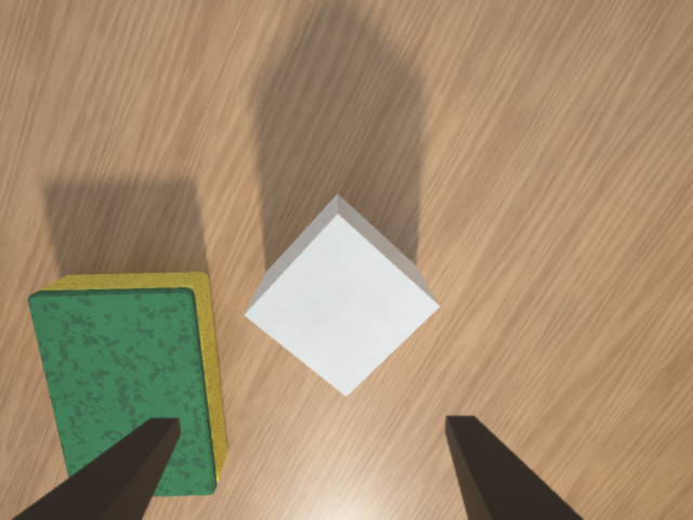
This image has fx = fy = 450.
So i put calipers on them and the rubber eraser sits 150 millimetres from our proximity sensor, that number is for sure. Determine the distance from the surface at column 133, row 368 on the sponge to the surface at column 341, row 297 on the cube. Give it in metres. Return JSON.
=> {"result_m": 0.108}
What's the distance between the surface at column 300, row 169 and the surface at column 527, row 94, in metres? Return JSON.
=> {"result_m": 0.11}
